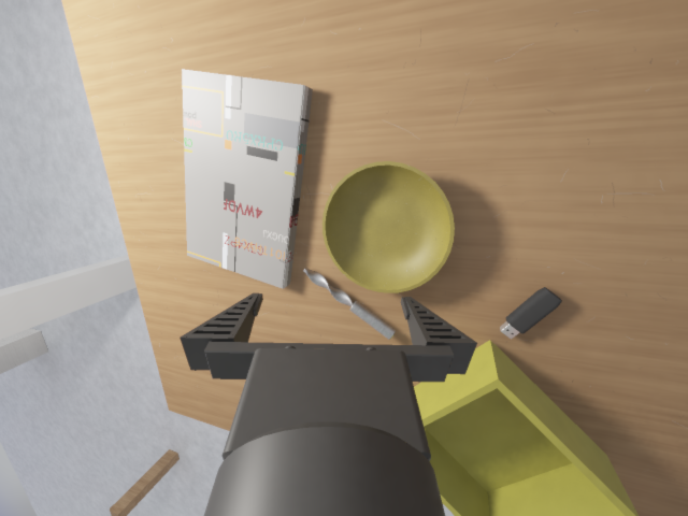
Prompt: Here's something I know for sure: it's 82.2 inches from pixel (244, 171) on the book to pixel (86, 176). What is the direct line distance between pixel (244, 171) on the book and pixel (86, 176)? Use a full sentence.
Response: The direct distance between pixel (244, 171) on the book and pixel (86, 176) works out to 82.2 inches.

